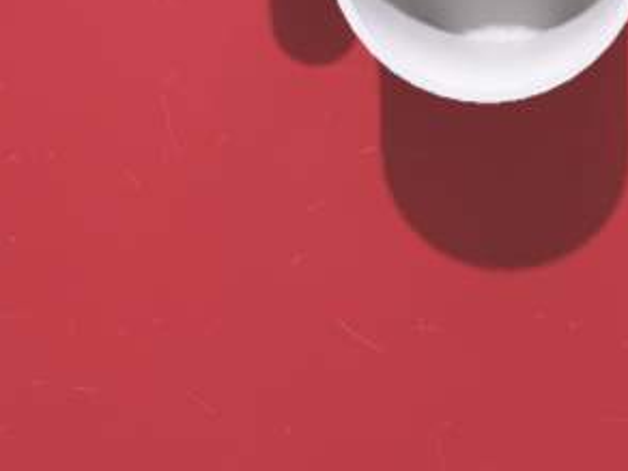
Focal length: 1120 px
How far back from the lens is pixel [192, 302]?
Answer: Pixel [192, 302] has a depth from the camera of 44.1 cm.
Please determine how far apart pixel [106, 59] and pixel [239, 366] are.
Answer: Measured in 3D, the distance from pixel [106, 59] to pixel [239, 366] is 12.6 cm.
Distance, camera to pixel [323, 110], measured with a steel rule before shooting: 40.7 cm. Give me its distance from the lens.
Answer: The depth of pixel [323, 110] is 40.7 cm.
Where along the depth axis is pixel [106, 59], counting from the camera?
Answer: The z-distance from the camera to pixel [106, 59] is 41.6 cm.
